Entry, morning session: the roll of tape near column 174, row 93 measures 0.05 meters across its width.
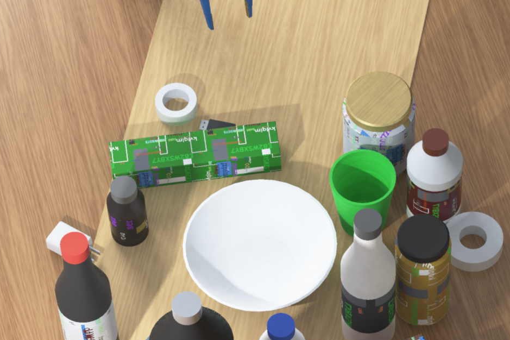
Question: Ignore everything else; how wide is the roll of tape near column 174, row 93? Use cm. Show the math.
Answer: Real size = 5.0 cm (your figure)
So the width is 5.0 cm.
